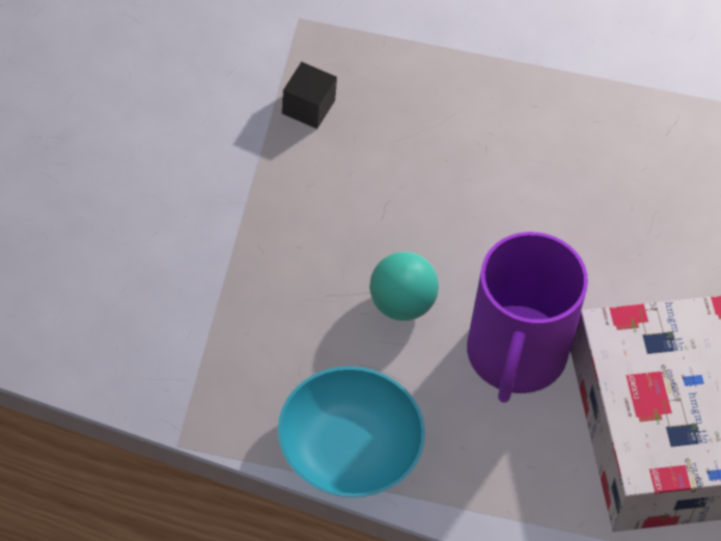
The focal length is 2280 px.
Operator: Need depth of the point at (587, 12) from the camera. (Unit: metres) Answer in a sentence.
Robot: The depth of the point at (587, 12) is 2.07 m.
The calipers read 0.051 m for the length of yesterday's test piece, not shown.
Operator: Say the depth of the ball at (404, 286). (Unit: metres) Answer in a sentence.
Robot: The camera sees the ball at (404, 286) at a depth of 1.84 m.
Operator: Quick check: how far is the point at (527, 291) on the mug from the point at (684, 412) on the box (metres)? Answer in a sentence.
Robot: The Euclidean distance from the point at (527, 291) on the mug to the point at (684, 412) on the box measures 0.17 m.
